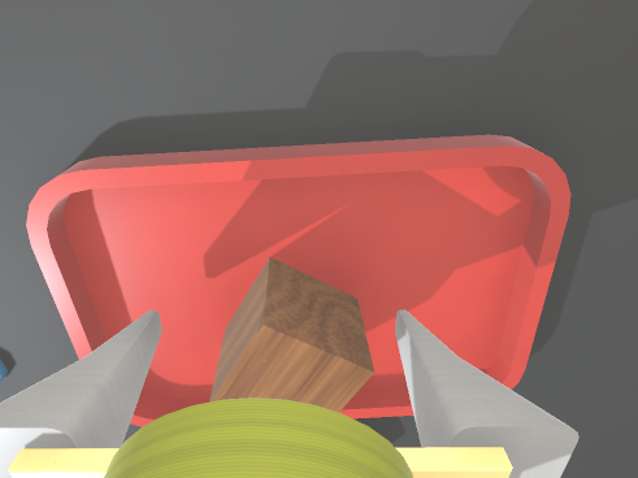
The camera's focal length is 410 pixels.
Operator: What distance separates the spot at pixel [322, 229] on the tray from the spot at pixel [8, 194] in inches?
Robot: 4.5 in
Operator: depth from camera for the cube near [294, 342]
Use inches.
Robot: 5.1 in
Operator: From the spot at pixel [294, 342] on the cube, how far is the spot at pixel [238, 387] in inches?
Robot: 1.1 in
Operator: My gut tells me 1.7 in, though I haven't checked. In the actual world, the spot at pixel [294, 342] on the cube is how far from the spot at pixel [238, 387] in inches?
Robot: 1.1 in
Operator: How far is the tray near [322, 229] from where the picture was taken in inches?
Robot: 6.2 in
